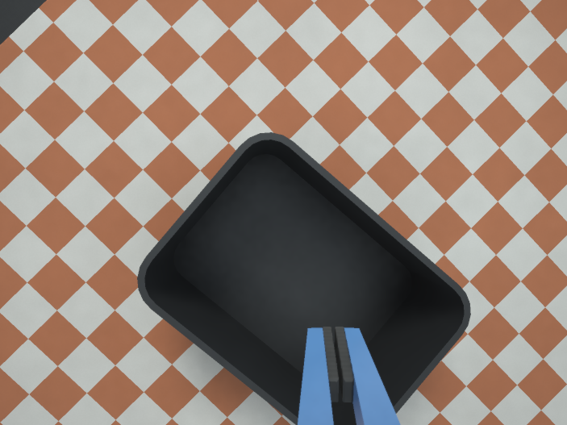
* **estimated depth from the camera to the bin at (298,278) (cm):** 23.8
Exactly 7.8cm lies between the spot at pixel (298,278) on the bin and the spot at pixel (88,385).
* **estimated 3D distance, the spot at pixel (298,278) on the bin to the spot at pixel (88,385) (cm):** 7.8
